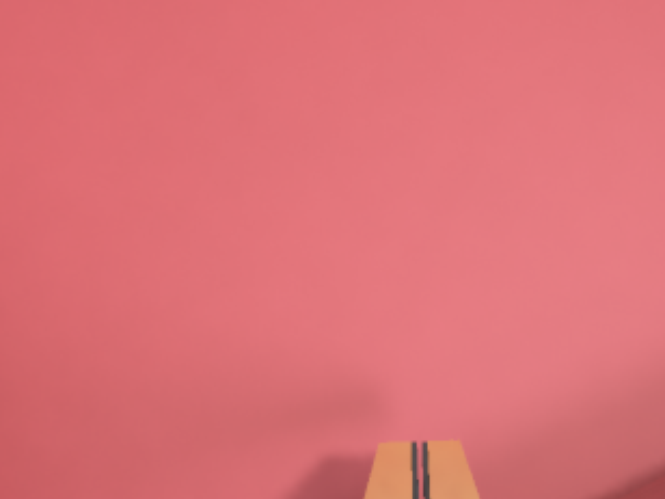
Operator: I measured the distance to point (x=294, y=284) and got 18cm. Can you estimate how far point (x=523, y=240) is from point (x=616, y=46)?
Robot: I get 4.3cm.
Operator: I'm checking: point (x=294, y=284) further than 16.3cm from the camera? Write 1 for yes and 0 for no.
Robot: 1
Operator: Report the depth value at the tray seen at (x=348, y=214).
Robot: The camera is 18.4cm from the tray seen at (x=348, y=214).
